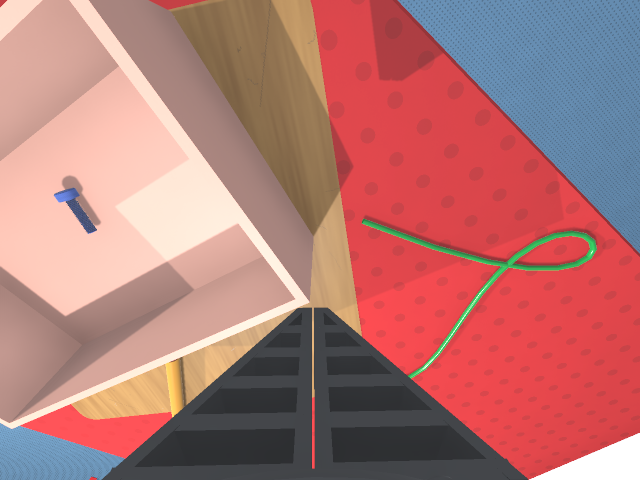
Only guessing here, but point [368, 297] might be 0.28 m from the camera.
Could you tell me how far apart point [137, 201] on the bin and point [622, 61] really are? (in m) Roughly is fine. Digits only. 1.2
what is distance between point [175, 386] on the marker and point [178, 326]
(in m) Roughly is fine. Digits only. 0.12
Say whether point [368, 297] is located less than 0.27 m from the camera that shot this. yep
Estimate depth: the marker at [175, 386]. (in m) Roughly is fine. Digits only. 0.26
